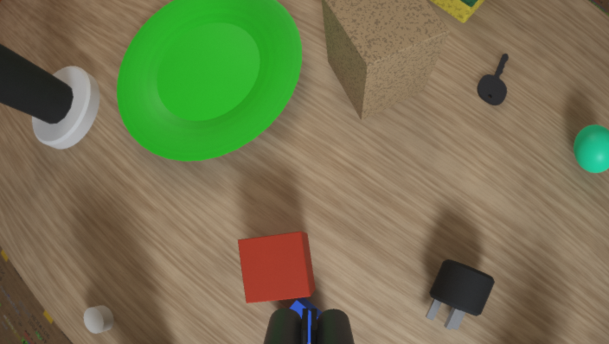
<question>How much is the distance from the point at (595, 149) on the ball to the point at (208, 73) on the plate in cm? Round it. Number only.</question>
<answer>35</answer>
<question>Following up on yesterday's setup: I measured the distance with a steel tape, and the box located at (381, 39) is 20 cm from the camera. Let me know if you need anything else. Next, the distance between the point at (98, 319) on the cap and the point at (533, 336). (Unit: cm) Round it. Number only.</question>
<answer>37</answer>
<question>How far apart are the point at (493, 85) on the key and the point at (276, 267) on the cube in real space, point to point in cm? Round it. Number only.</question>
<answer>23</answer>
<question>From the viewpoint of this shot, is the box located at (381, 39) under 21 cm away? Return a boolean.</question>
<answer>true</answer>
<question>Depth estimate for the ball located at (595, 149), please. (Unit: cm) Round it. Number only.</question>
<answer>23</answer>
